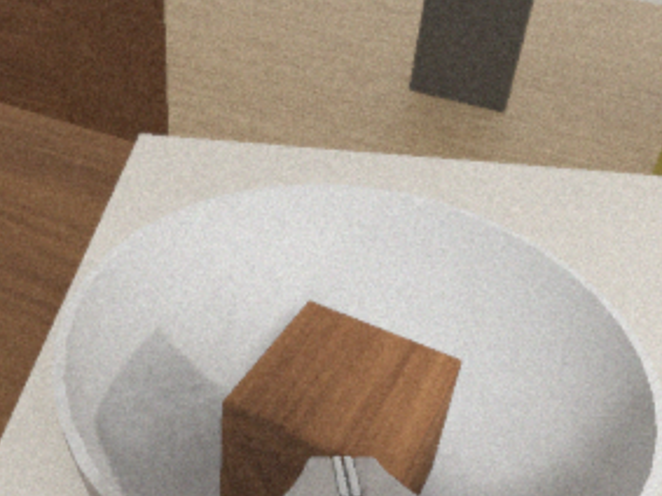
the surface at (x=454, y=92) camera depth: 111 in
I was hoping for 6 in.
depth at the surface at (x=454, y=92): 111 in
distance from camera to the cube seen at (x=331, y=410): 8 in
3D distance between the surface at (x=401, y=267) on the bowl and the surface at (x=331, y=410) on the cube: 4 in
